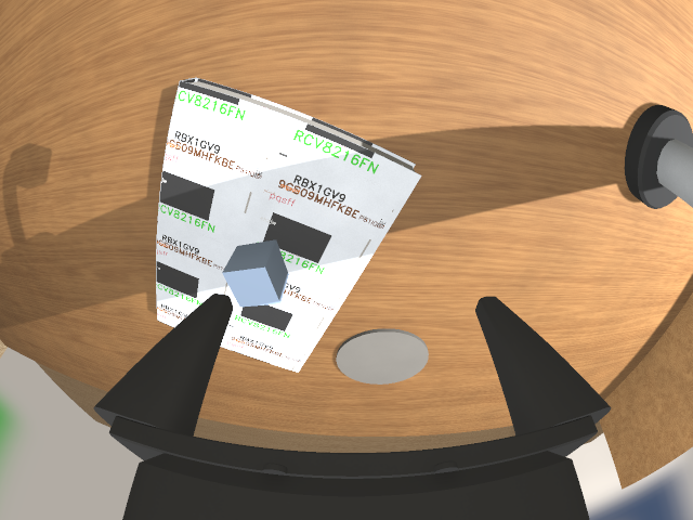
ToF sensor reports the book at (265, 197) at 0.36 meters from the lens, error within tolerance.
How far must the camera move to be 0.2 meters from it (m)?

0.16 meters

